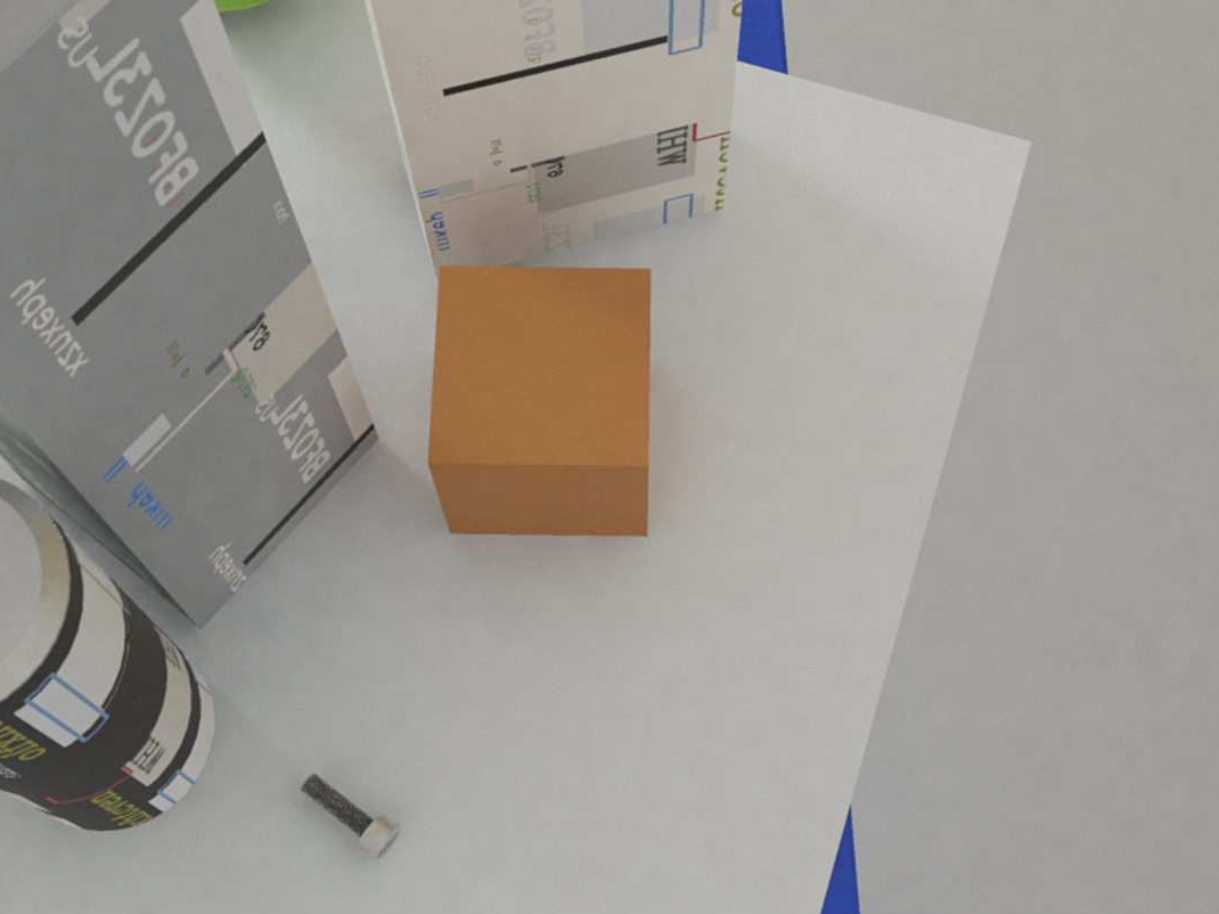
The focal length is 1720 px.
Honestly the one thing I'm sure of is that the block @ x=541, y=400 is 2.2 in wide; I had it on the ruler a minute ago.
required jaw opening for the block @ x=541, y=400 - 2.2 in
